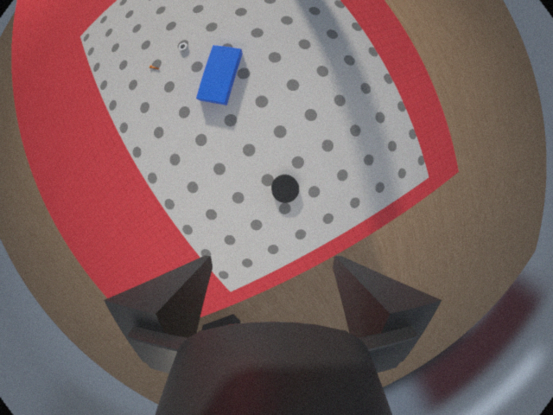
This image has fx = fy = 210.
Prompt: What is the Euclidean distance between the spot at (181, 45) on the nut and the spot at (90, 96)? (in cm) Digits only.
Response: 20.4

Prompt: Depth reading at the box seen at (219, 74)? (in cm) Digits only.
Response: 23.7

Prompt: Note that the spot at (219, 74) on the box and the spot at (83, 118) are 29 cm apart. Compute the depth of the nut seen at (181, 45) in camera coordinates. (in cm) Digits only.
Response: 23

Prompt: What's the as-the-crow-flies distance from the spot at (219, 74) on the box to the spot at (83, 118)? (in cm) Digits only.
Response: 29

